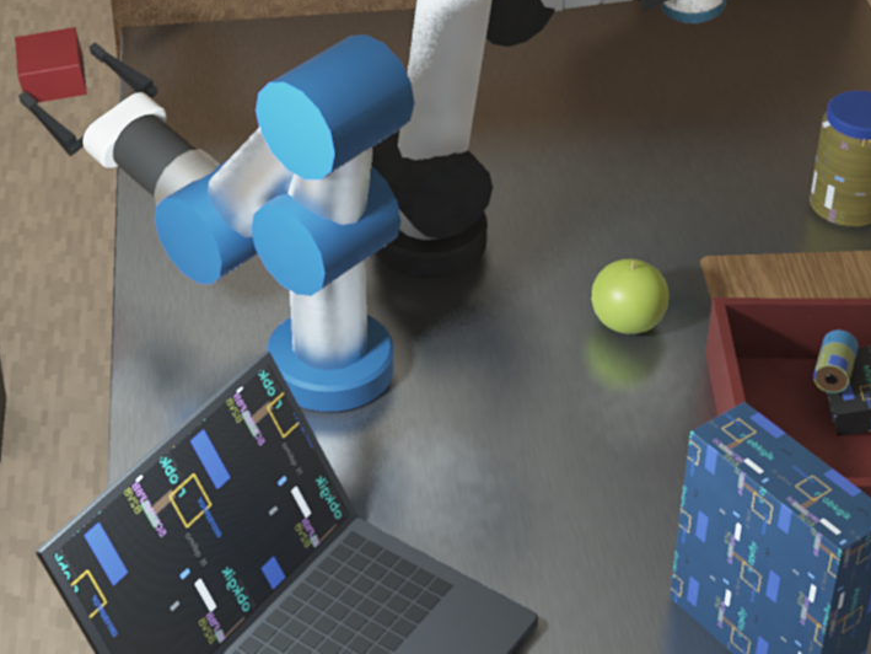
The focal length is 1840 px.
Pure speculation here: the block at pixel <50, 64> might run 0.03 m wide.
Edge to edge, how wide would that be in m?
0.07 m

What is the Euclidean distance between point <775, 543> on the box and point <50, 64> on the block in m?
0.93 m

